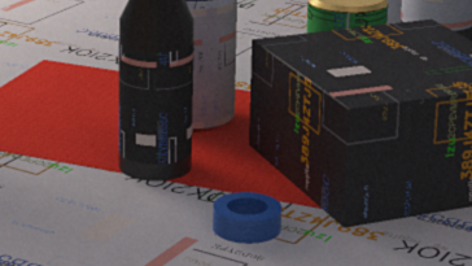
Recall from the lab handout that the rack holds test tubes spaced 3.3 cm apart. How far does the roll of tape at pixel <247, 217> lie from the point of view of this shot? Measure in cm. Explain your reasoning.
Real size ≈ 5.1 cm
Endpoints: (213, 217), (280, 217)
Size in pixels = 280 − 213 = 67 px
Focal length ≈ 1520 px
Distance = focal length × real size ÷ size in pixels = 1520 × 5.1 ÷ 67 = 115.7 cm
